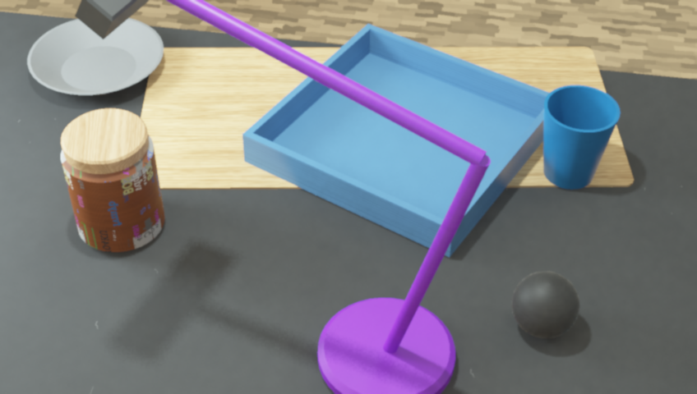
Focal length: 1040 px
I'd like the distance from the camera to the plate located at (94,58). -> Roughly 117 centimeters from the viewpoint.
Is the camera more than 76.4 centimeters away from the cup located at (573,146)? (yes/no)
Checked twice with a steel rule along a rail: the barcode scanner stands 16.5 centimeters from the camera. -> yes
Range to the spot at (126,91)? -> 113.5 centimeters, roughly.
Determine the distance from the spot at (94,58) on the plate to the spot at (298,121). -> About 25.7 centimeters.
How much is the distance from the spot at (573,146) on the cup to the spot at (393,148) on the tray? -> I get 18.5 centimeters.
